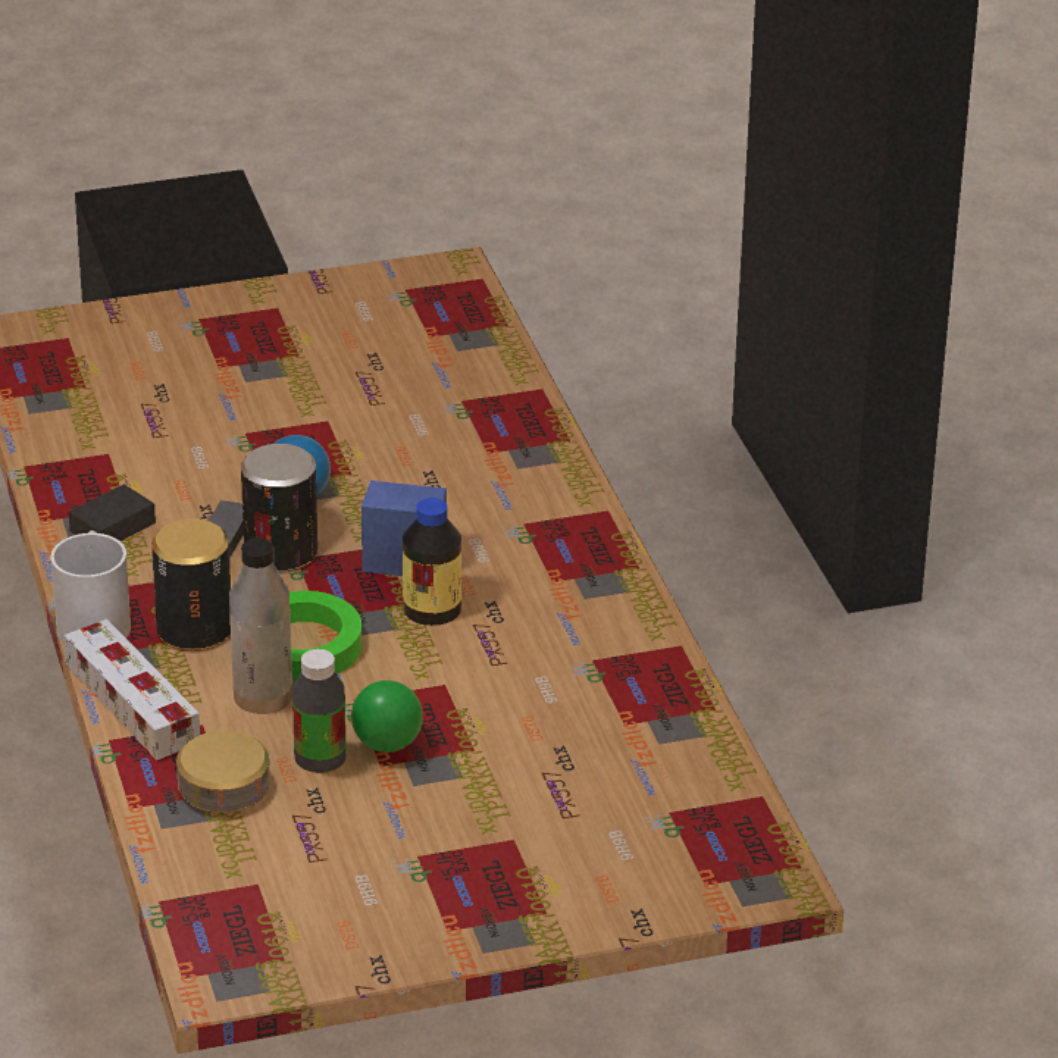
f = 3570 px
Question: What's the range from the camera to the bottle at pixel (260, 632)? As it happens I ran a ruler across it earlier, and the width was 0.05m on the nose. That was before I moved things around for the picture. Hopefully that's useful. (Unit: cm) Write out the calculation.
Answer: Physical size ≈ 5.0 cm, as given
Opposite edges: (231, 626), (290, 625)
Size in pixels = √((290 - 231)² + (626 - 625)²) = 59 px
Distance from the camera = focal length · physical size / size in pixels = 3570 · 5.0 / 59 = 302.5 cm
